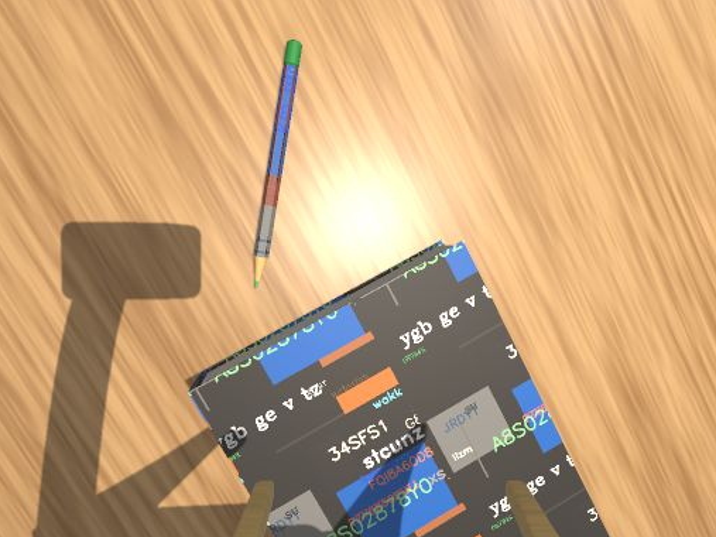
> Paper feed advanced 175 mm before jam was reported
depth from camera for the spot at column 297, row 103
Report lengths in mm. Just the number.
228
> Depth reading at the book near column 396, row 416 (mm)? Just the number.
213
